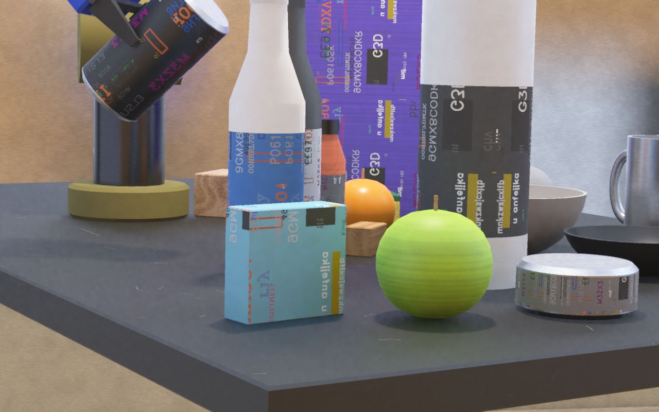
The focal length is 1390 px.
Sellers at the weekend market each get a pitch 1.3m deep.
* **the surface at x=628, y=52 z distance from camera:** 3.849m.
